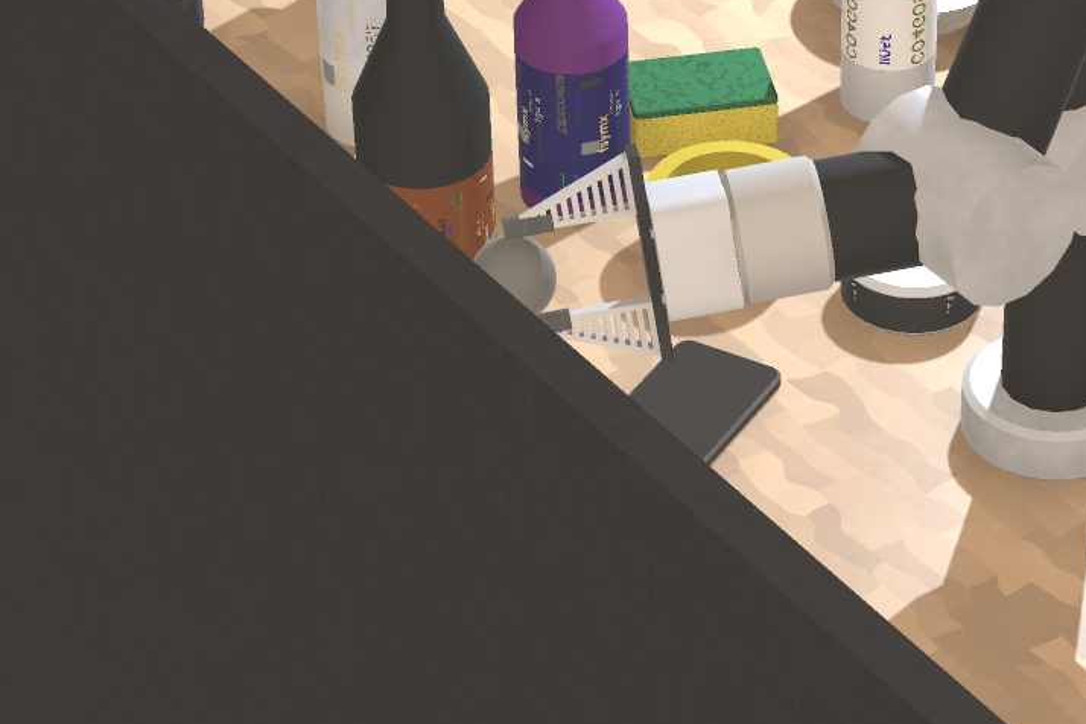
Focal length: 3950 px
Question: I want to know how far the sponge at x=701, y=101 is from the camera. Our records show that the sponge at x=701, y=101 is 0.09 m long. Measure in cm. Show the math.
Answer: Real size = 9.0 cm, as given
Endpoints: (631, 110), (776, 94)
Size in pixels = sqrt((776 - 631)**2 + (110 - 94)**2) = 146 px
Depth = focal length * real size / size in pixels = 3950 * 9.0 / 146 = 243.5 cm
